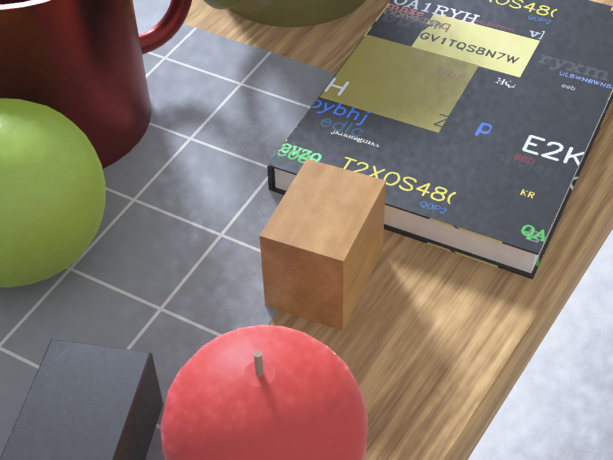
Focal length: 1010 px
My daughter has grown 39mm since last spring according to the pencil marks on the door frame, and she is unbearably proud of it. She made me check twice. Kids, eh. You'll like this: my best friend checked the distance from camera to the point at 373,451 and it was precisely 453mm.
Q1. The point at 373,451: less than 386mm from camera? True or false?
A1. false

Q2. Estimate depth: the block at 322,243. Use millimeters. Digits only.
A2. 468

